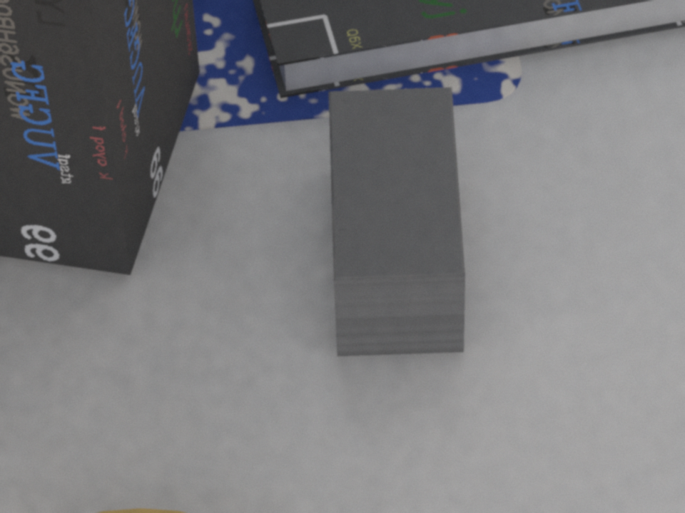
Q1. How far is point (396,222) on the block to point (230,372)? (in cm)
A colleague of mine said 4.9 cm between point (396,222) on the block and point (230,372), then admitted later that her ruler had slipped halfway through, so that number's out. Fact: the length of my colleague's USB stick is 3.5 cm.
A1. 5.7

